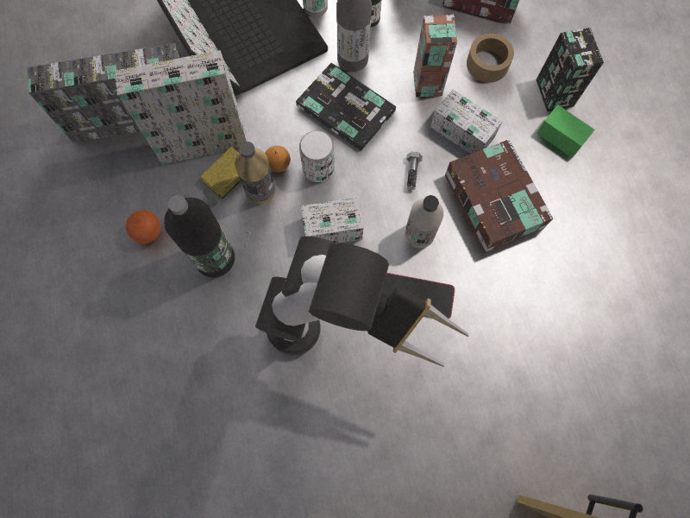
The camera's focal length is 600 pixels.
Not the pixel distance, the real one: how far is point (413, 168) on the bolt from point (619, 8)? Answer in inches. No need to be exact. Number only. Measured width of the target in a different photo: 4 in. 28
